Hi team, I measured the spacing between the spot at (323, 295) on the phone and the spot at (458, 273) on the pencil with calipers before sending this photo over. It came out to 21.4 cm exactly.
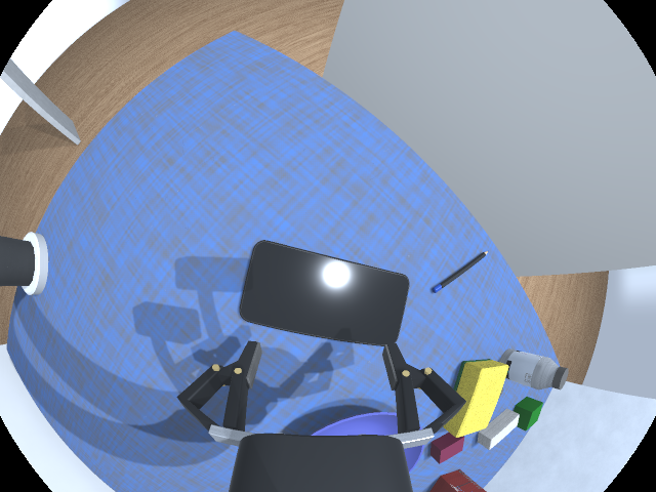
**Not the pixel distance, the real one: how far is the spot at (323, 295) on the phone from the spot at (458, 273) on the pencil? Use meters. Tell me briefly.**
0.214 meters

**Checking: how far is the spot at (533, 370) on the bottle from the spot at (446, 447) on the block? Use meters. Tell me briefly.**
It comes to 0.204 meters.

